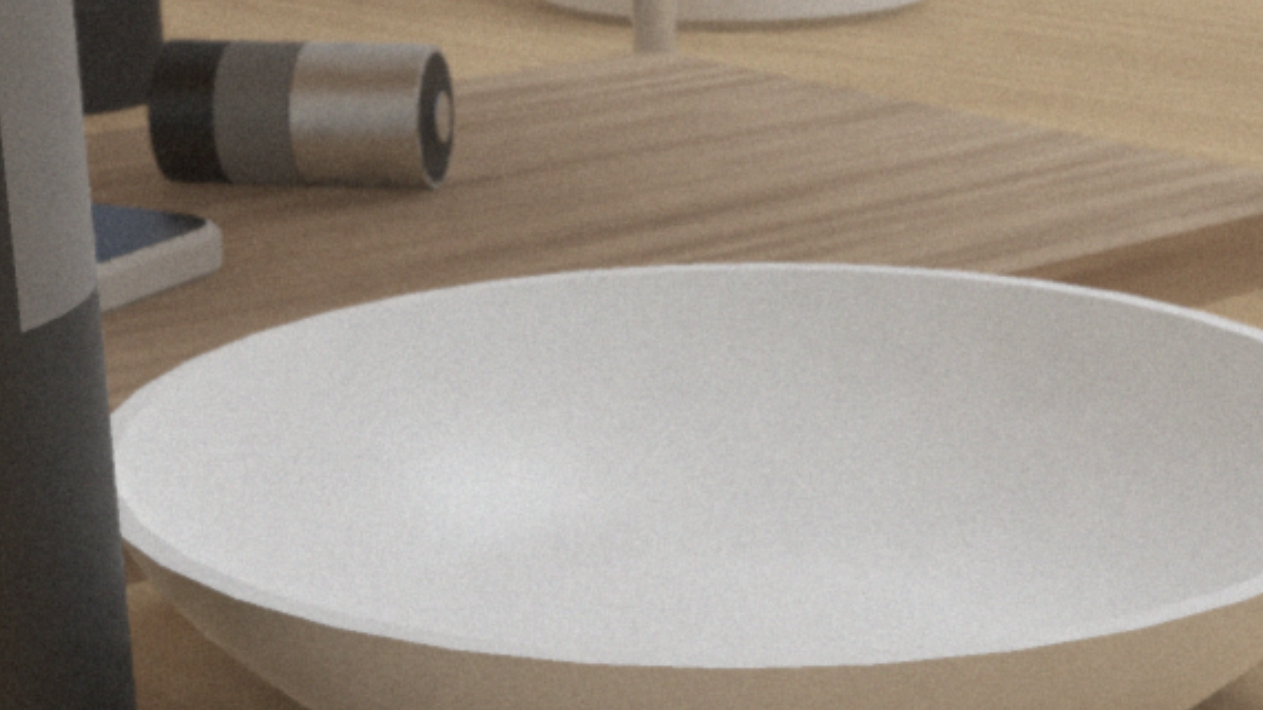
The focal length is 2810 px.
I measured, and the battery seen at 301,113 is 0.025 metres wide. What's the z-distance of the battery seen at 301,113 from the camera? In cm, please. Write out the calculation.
Real span ≈ 2.5 cm (given)
Edges: (300, 184), (303, 43)
Span in pixels = √((303 − 300)² + (184 − 43)²) = 141 px
Distance = focal length × real span ÷ span in pixels = 2810 × 2.5 ÷ 141 = 49.8 cm
